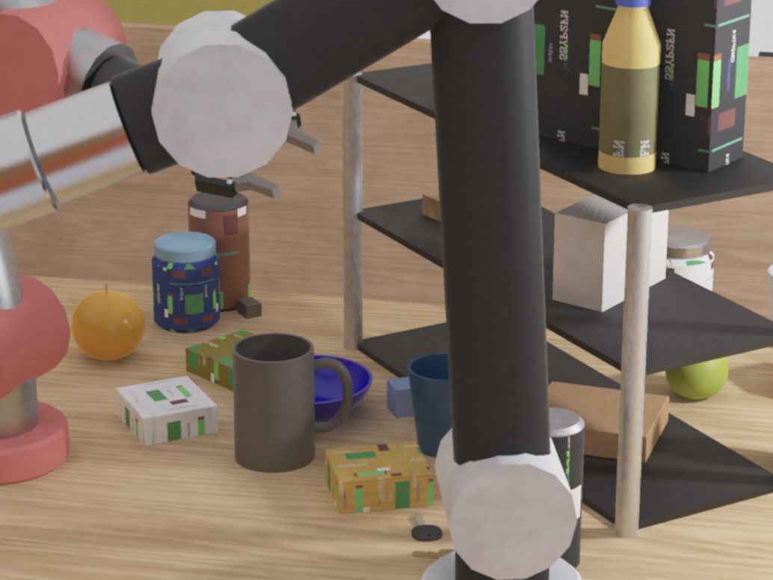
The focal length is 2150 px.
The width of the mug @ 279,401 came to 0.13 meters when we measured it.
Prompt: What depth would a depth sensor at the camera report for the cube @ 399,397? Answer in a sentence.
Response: The depth is 2.42 meters.

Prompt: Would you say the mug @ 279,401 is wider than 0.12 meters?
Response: yes

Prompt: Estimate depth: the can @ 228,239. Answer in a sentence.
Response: The depth is 2.7 meters.

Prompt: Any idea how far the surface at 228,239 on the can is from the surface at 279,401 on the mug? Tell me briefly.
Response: 0.49 meters

